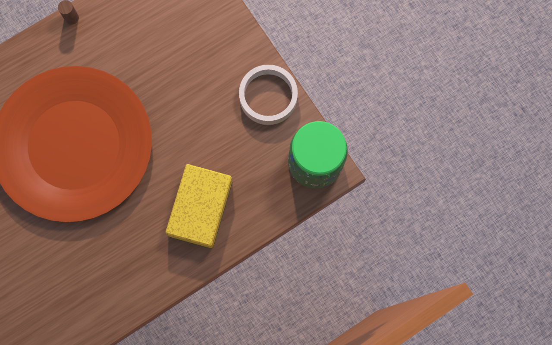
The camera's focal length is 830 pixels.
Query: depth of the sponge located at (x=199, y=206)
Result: around 125 cm
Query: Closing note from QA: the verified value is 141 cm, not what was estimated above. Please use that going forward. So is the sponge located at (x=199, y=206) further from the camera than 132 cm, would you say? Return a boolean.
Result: true
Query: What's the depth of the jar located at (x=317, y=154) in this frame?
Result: around 136 cm
